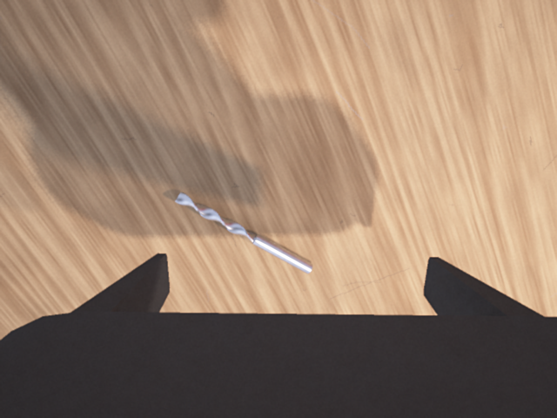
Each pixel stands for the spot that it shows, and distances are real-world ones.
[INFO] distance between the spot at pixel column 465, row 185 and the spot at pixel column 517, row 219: 1.6 inches.
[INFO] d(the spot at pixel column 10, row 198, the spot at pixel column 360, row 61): 7.6 inches.
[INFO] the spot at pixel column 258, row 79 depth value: 6.4 inches.
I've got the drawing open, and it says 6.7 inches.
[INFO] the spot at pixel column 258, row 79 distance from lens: 6.7 inches.
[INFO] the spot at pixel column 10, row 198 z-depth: 7.1 inches.
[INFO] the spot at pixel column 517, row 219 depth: 7.9 inches.
